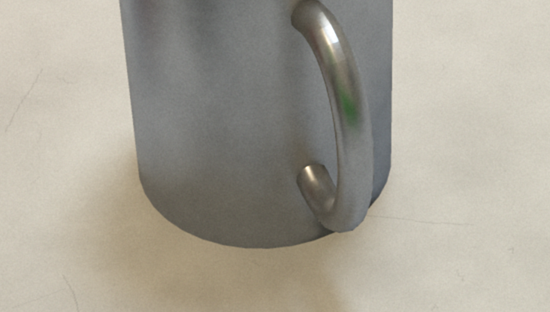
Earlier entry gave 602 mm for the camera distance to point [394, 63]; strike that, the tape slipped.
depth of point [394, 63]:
631 mm.
